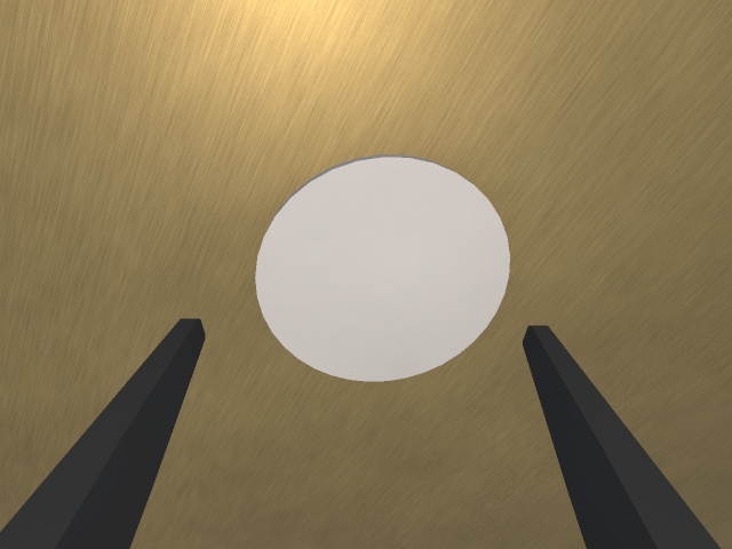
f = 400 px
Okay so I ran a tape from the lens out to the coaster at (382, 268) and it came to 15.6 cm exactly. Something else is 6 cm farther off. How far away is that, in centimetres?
That comes to 21.6 cm.

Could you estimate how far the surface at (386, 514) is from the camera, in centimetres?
Depth: 24.2 cm.

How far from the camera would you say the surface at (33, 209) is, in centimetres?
The depth is 13.7 cm.

